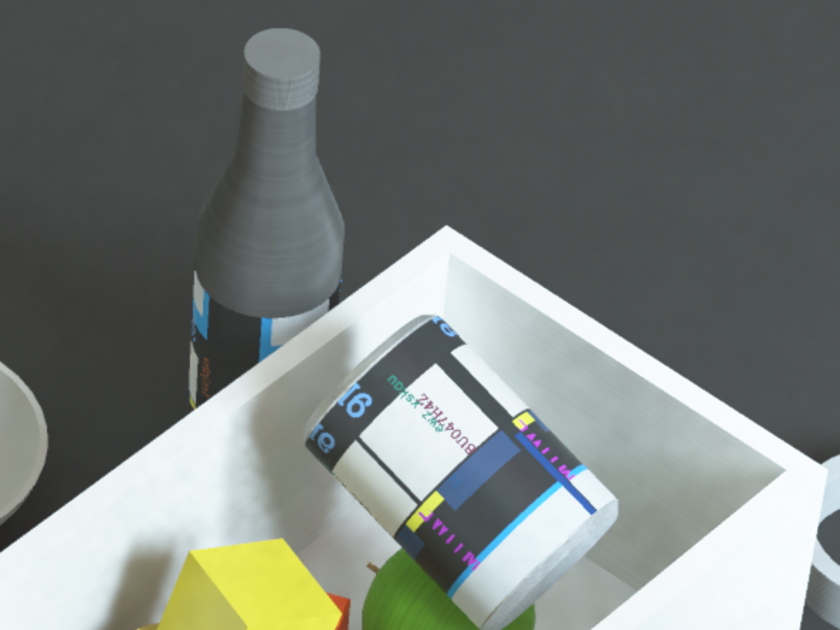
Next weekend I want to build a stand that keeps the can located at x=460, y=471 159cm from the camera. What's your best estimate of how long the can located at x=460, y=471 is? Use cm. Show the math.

Depth ≈ 202.2 cm
Edges: (358, 366), (561, 577)
Size in the image = sqrt((561 - 358)^2 + (577 - 366)^2) = 293 px
Focal length ≈ 5200 px
Physical size = depth * size in the image / focal length = 202.2 * 293 / 5200 = 11.4 cm
